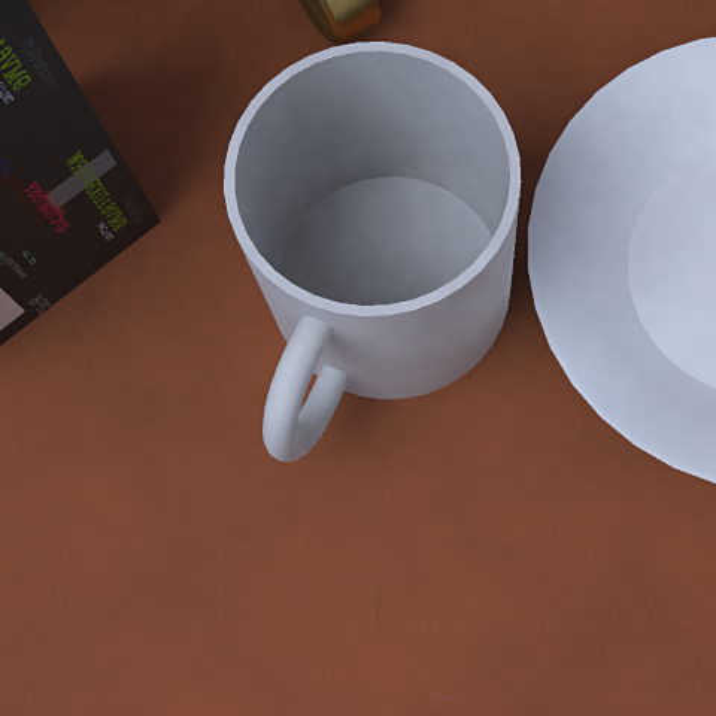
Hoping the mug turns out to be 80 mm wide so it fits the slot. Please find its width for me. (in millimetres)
75 mm

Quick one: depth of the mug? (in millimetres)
459 mm

